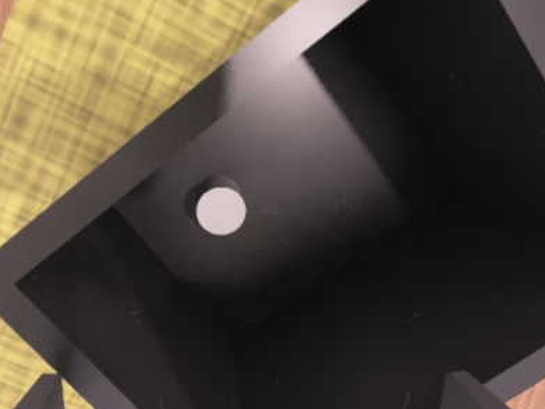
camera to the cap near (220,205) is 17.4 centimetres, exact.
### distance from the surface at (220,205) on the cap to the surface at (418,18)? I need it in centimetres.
8.7 centimetres

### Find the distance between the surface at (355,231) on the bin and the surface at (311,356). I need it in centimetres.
It comes to 6.2 centimetres.

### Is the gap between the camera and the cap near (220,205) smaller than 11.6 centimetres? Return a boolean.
False

